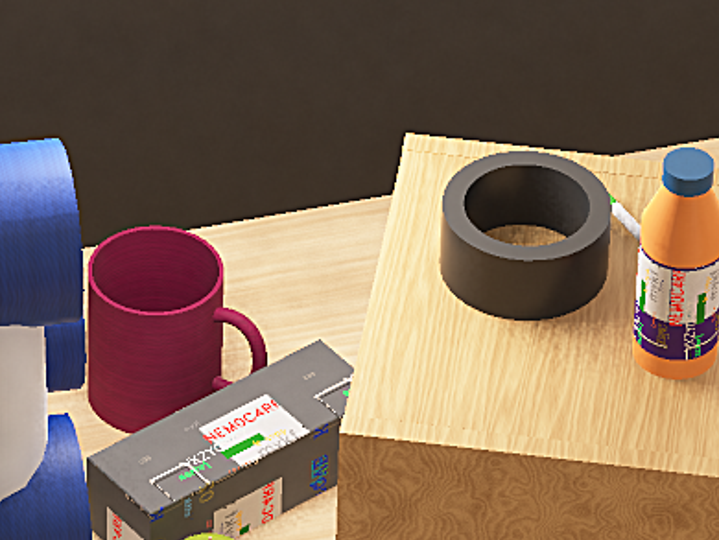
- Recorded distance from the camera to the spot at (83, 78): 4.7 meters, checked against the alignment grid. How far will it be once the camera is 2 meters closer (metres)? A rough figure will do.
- 2.7 meters.
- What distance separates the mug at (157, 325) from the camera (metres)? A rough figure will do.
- 4.3 meters.
